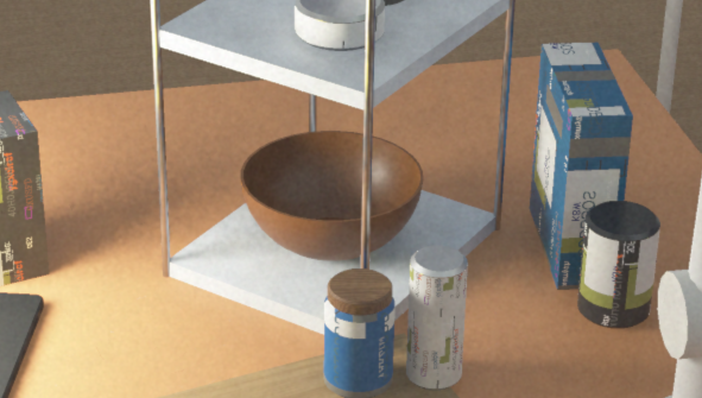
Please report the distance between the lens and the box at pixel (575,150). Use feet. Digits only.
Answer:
6
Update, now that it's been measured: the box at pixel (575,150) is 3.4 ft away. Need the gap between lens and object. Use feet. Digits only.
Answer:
3.4
